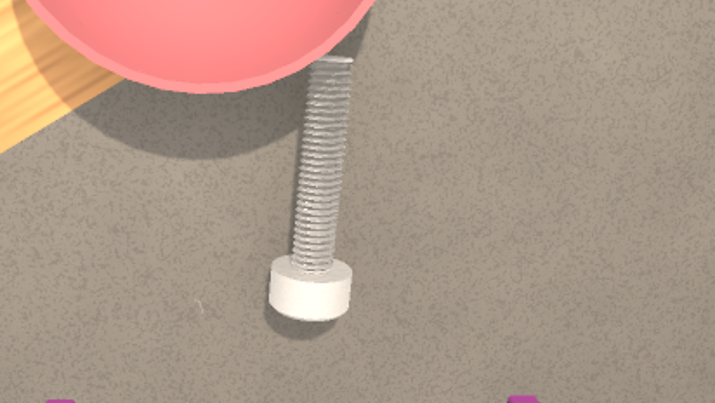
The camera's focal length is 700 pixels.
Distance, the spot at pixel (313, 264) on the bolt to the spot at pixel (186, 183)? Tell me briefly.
Just about 57 millimetres.

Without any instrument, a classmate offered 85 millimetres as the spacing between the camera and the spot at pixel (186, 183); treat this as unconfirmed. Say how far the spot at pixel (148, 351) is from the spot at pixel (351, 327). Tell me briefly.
83 millimetres

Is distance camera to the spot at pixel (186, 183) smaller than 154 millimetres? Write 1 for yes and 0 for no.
0

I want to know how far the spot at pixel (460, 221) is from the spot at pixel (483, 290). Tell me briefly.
About 33 millimetres apart.

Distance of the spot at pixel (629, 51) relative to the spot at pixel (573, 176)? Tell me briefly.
Roughly 52 millimetres.

